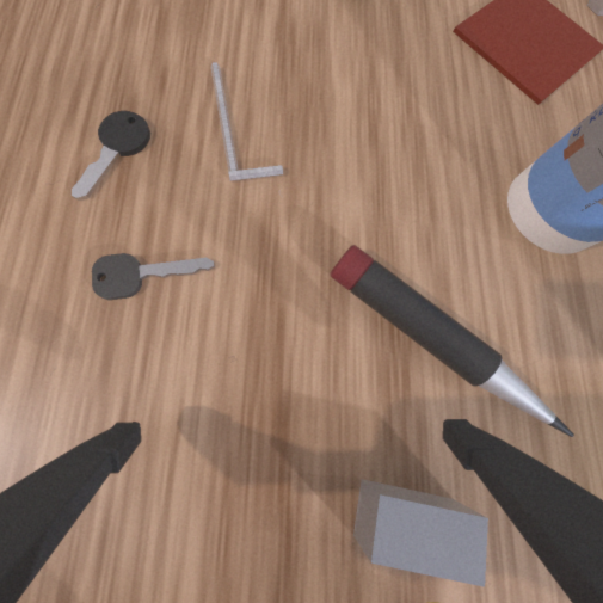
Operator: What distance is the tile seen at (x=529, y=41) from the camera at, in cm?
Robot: 21.6 cm
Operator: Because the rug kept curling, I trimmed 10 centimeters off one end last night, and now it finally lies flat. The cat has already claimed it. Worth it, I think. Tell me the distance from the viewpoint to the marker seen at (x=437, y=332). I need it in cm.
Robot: 15 cm
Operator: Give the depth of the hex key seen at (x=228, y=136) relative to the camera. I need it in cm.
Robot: 17.7 cm
